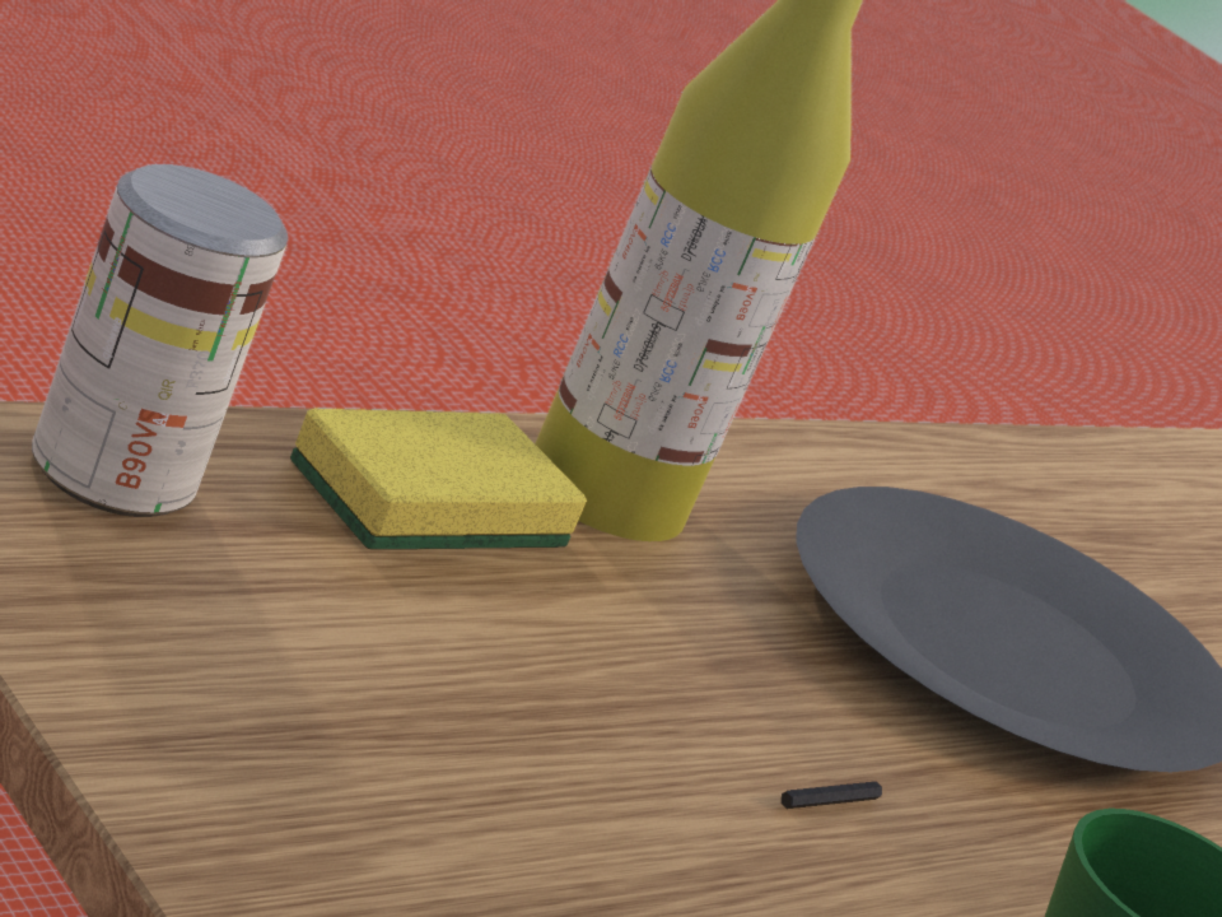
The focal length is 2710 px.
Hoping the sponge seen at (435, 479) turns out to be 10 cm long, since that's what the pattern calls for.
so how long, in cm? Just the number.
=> 11.5
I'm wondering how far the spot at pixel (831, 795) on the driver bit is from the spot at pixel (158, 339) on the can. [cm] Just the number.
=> 30.9
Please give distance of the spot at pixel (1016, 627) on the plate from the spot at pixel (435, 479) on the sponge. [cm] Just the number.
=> 30.2
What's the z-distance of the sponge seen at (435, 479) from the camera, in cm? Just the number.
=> 110.1
